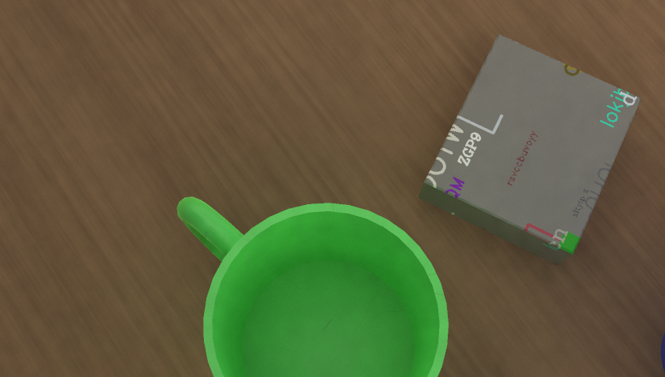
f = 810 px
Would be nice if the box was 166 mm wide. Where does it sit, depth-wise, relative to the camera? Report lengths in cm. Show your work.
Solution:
Real size ≈ 7.0 cm
Edges: (456, 117), (603, 183)
Apparent size = √((603 − 456)² + (183 − 117)²) = 161 px
Distance from the camera = focal length × real size ÷ apparent size = 810 × 7.0 ÷ 161 = 35.2 cm
